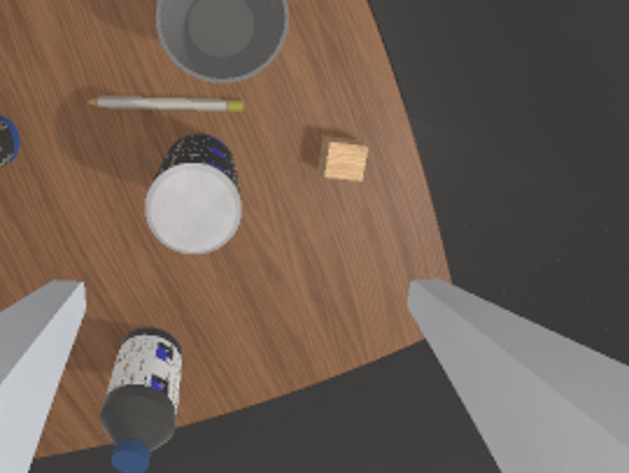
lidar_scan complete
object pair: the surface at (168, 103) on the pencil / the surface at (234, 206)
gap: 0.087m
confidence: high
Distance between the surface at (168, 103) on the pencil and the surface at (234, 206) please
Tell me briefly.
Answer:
It's 0.087m, as stated.
